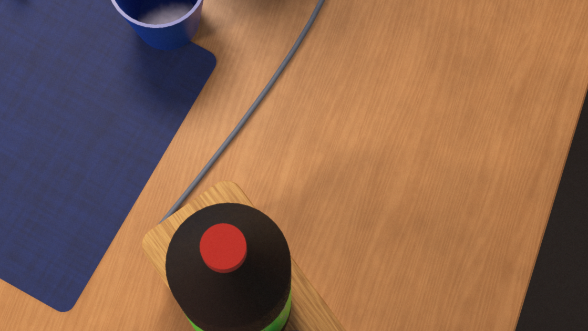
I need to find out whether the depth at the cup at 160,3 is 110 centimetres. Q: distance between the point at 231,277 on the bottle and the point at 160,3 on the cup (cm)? ~49.3 cm
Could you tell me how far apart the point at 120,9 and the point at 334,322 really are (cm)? ~33.3 cm
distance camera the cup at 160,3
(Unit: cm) ~136.4 cm
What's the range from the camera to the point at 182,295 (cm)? ~97.5 cm
